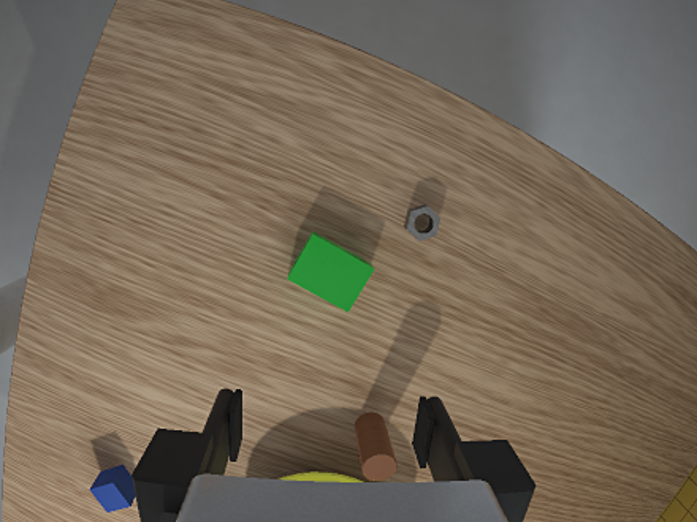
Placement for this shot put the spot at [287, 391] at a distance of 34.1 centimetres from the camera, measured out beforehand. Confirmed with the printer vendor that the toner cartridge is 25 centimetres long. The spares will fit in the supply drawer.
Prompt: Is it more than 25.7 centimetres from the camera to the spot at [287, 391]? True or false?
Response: true

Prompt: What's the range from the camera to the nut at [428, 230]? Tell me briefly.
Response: 31.9 centimetres from the camera.

